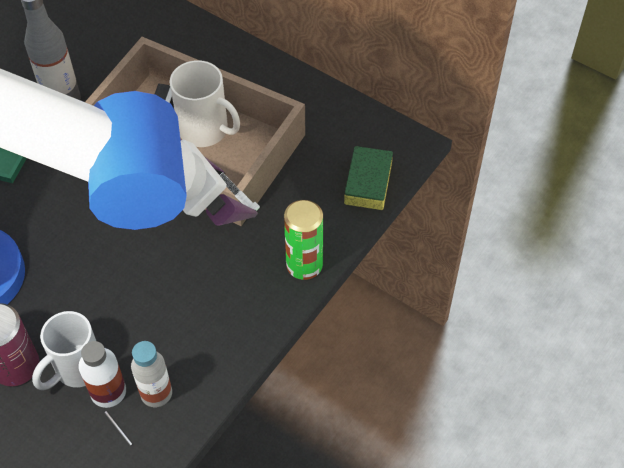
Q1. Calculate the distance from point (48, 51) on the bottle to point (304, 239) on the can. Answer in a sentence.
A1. The direct distance between point (48, 51) on the bottle and point (304, 239) on the can works out to 50.5 cm.

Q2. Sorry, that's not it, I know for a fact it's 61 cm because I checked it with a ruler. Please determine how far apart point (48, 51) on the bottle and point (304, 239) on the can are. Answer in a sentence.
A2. Between point (48, 51) on the bottle and point (304, 239) on the can, the distance is 61 cm.

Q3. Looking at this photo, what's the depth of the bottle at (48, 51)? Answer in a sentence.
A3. Seen from the camera, the bottle at (48, 51) lies at a depth of 191.6 cm.

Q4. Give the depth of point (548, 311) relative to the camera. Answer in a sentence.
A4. In camera coordinates, point (548, 311) has a depth of 286.5 cm.

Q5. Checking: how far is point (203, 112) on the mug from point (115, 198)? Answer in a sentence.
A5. Measured point to point, point (203, 112) on the mug and point (115, 198) are 55.1 cm apart.

